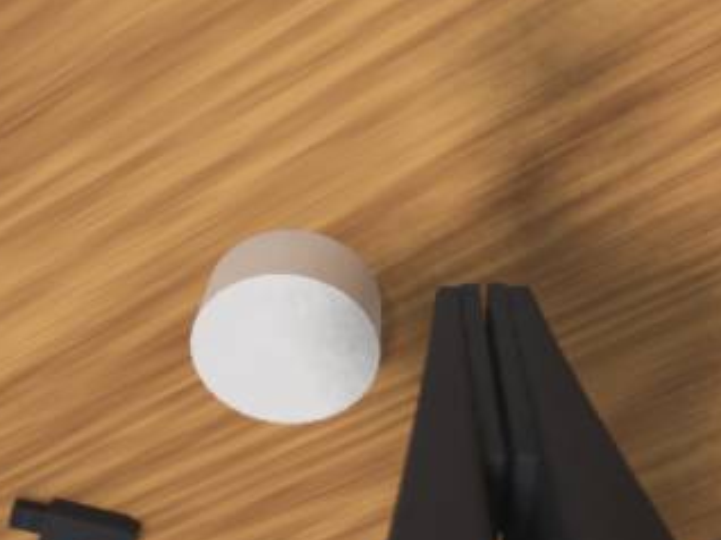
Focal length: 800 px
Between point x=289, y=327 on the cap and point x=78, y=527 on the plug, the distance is 0.13 metres.
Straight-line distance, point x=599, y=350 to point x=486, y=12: 0.12 metres.
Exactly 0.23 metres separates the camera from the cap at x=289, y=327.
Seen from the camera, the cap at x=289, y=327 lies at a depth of 0.23 metres.
